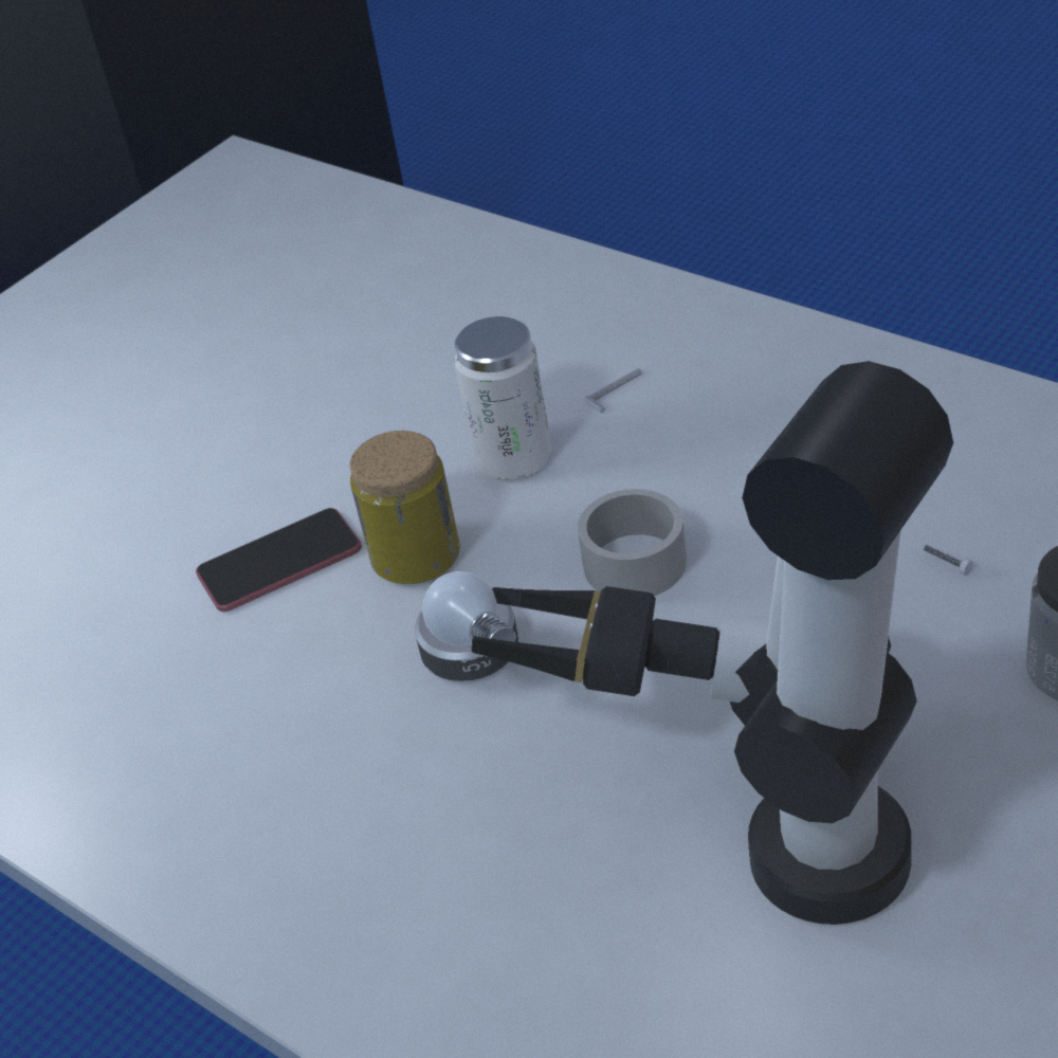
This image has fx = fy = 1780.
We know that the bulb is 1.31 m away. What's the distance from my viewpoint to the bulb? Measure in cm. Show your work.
Distance from the camera = 131.0 cm (given)
So the depth is 131.0 cm.
